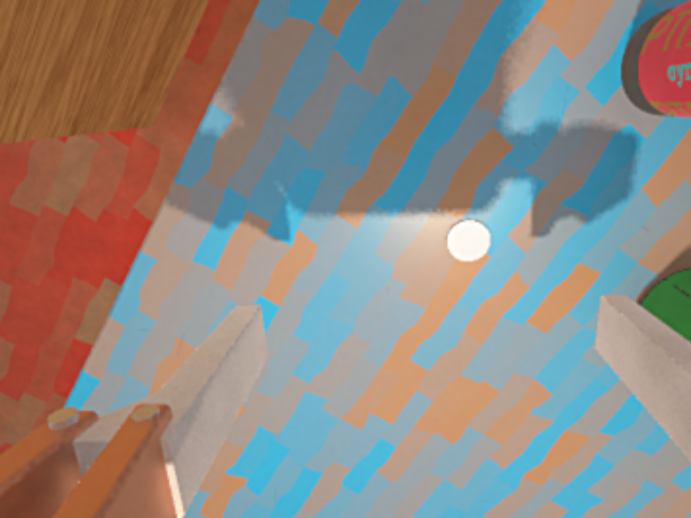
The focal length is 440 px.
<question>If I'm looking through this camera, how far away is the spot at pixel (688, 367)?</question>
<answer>I'd estimate 8.7 centimetres.</answer>
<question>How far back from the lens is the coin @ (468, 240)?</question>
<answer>Depth: 20.3 centimetres.</answer>
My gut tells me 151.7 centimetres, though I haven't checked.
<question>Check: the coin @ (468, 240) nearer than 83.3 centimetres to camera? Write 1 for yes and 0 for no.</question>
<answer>1</answer>
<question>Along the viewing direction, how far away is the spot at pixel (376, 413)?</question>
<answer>It's 24.8 centimetres away.</answer>
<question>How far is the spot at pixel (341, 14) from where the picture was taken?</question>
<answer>Looks like 18 centimetres.</answer>
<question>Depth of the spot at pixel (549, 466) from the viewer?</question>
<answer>Its depth is about 24.6 centimetres.</answer>
